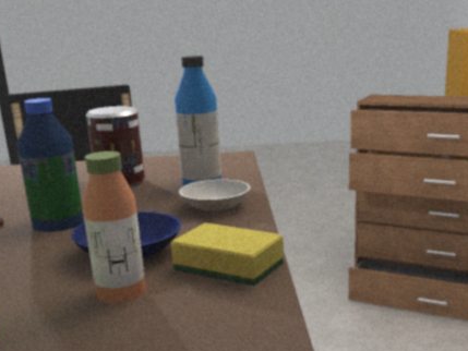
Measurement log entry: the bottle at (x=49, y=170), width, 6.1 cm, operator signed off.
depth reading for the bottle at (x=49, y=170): 74.5 cm
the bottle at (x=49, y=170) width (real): 6.1 cm
